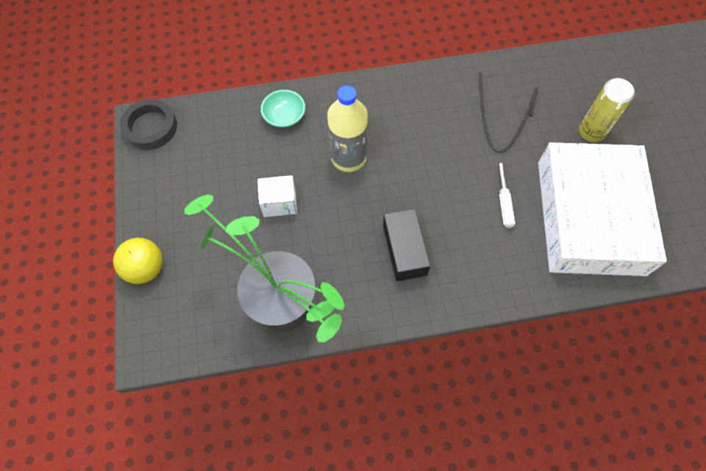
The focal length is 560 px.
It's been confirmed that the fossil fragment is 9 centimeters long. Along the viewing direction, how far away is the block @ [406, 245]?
Approximately 97 centimeters.
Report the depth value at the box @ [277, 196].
Approximately 100 centimeters.
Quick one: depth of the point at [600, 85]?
Approximately 116 centimeters.
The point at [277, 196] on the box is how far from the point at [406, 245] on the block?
Approximately 24 centimeters.
